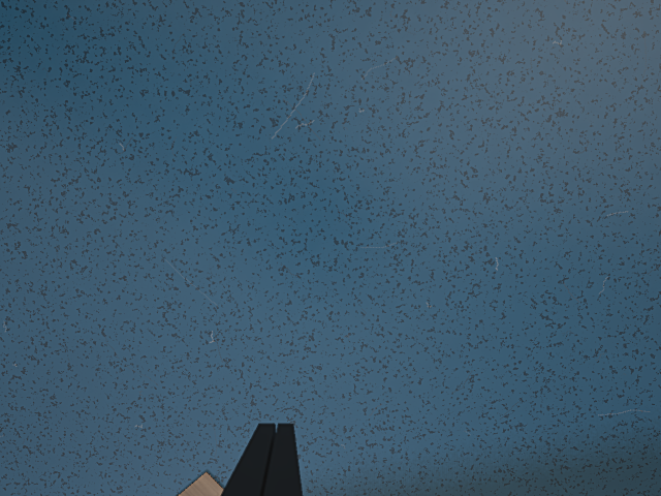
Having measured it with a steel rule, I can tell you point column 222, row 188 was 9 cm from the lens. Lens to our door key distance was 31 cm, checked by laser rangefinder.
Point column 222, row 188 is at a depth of 9 cm.
